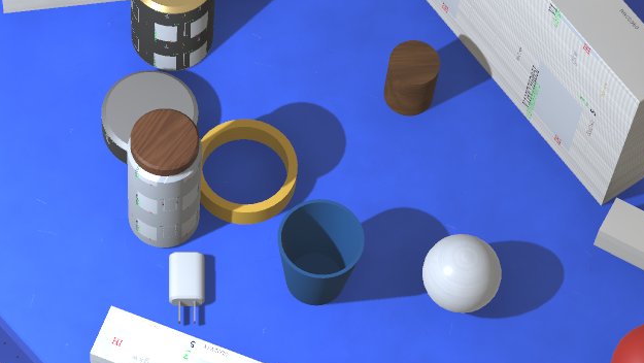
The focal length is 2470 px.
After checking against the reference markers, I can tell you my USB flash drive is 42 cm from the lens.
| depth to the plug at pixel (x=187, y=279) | 210 cm |
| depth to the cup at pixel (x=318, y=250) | 214 cm |
